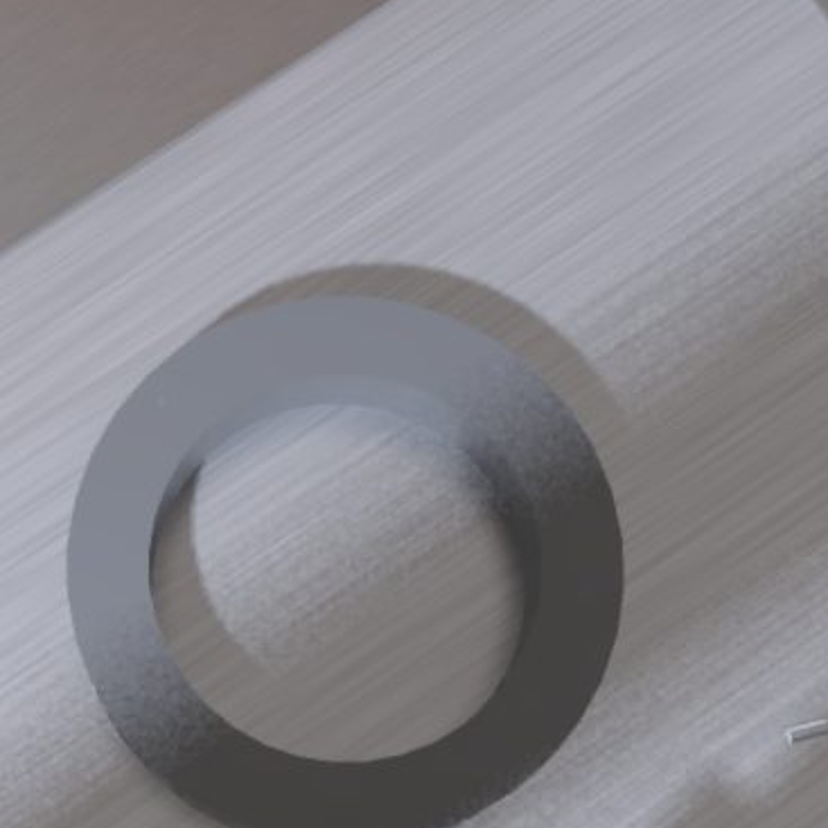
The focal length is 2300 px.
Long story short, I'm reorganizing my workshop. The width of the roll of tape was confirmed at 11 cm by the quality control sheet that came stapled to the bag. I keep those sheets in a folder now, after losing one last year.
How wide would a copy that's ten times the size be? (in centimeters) 110 cm.
